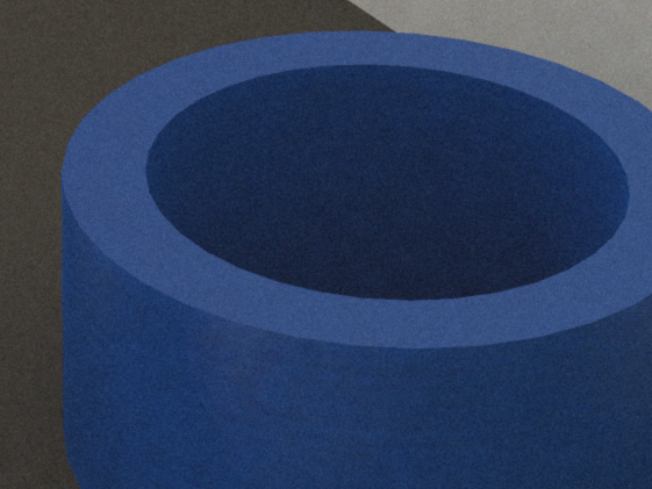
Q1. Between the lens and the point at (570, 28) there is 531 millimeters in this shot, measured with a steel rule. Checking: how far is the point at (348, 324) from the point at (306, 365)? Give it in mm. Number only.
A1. 8

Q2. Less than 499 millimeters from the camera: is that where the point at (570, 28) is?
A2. nope

